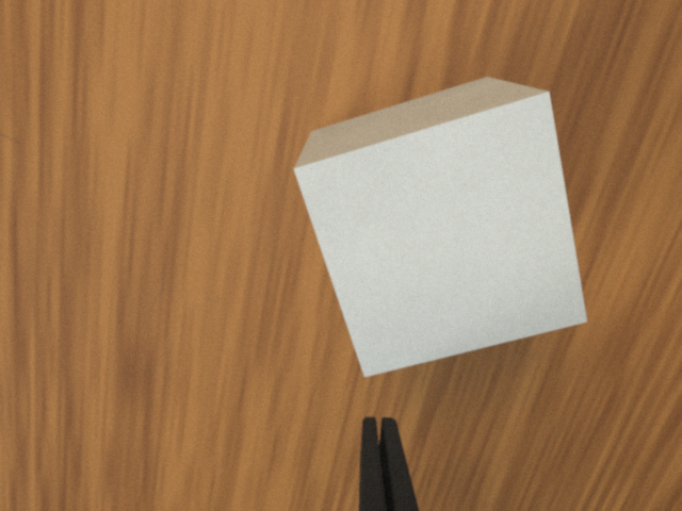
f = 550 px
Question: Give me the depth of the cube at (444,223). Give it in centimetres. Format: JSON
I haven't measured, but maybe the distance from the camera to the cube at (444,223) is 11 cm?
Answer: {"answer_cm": 9.2}

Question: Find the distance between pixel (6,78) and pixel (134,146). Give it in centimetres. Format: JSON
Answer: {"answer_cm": 3.1}

